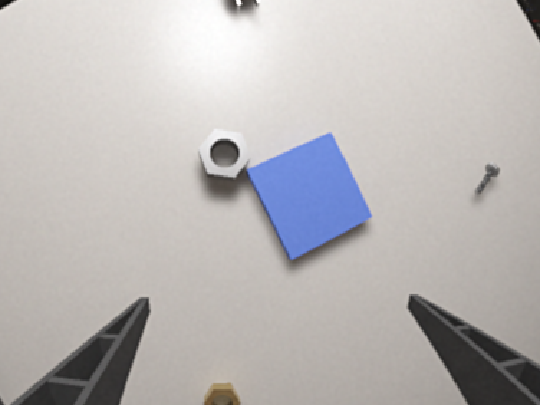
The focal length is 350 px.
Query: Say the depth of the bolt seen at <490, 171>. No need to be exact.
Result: 23 cm
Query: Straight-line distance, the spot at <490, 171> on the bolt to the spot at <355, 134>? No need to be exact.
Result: 11 cm
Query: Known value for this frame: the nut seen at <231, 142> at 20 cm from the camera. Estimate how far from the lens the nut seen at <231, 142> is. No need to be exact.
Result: 20 cm
